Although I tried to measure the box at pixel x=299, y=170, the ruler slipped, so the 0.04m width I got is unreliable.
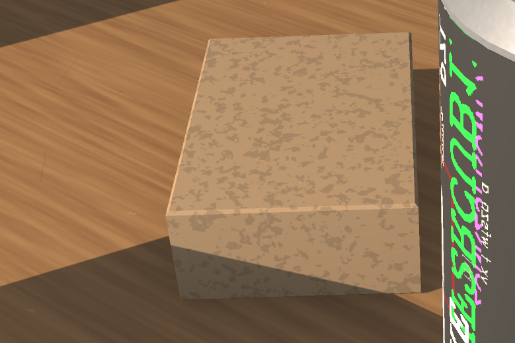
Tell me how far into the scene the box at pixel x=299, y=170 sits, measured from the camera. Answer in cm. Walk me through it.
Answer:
Real span ≈ 6.0 cm
Endpoints: (176, 170), (416, 162)
Apparent span = √((416 - 176)² + (170 - 162)²) = 240 px
Focal length ≈ 1180 px
Distance from the camera = focal length · real span / apparent span = 1180 · 6.0 / 240 = 29.5 cm
